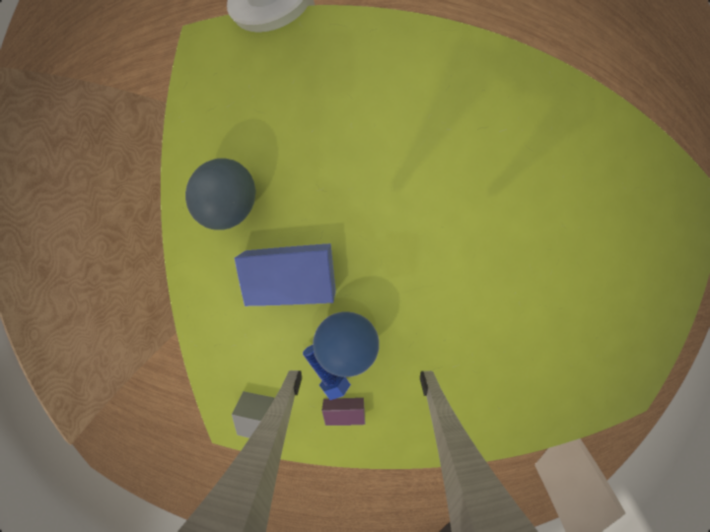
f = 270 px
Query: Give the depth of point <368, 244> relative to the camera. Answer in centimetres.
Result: 27.2
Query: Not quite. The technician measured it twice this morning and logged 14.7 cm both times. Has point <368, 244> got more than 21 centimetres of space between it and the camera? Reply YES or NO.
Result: NO
